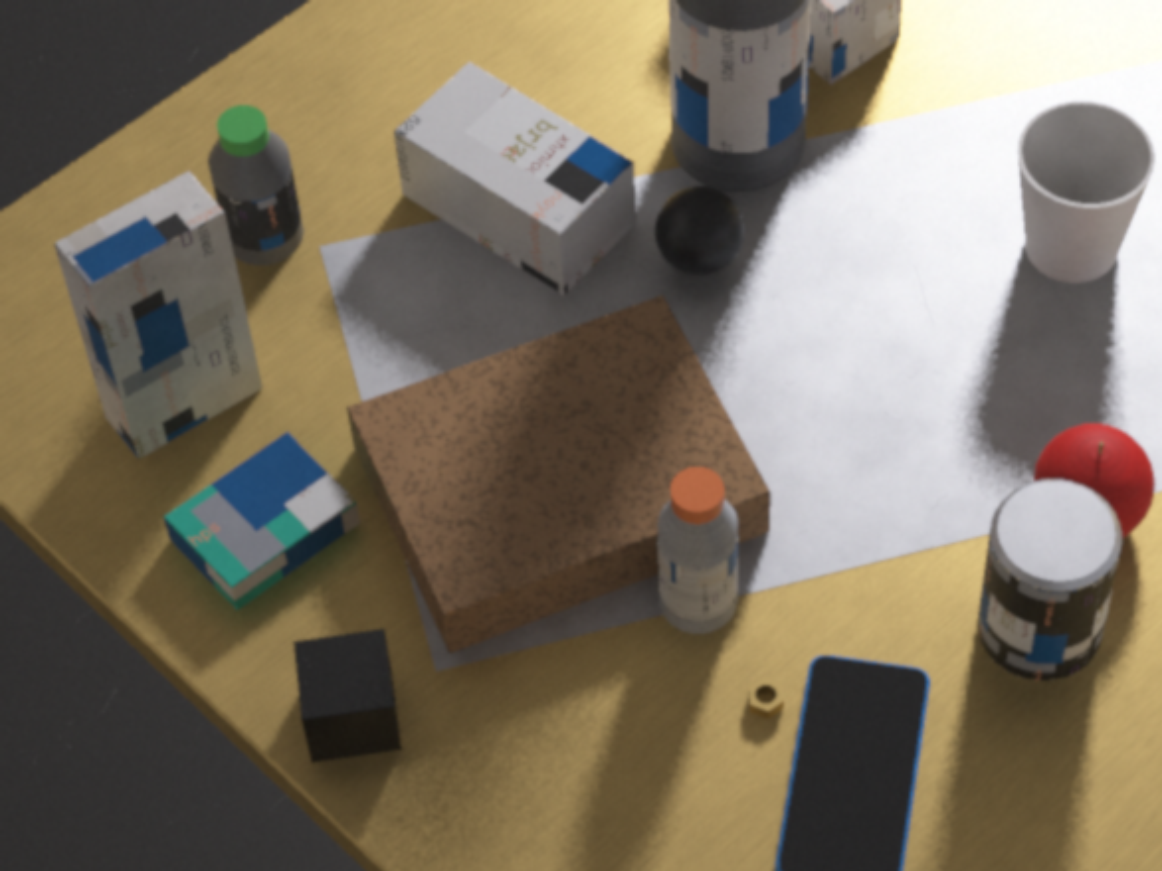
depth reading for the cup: 1.93 m
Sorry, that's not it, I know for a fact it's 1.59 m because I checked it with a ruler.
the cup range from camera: 1.59 m
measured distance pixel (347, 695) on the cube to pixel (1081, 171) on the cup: 0.48 m
